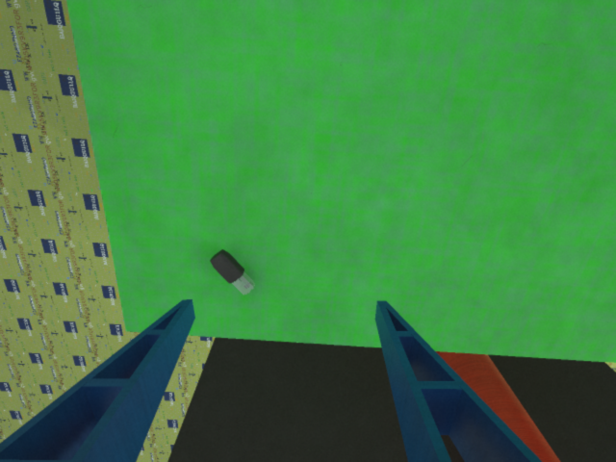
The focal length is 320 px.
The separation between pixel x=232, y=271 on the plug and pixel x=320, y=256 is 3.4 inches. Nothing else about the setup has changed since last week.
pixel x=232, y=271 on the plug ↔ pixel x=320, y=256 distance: 3.4 inches
